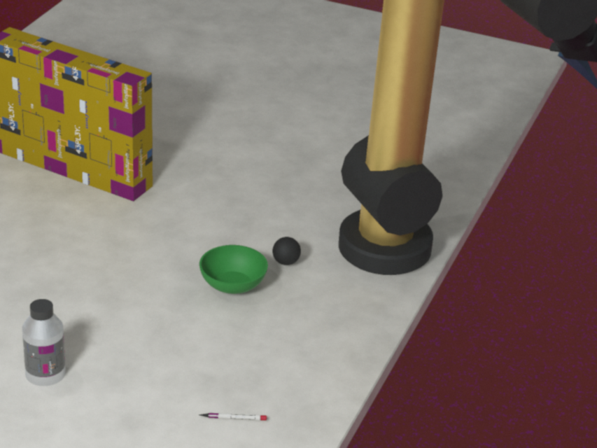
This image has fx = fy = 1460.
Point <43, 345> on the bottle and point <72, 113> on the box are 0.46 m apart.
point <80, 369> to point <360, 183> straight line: 0.44 m
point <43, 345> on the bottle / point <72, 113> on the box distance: 0.46 m
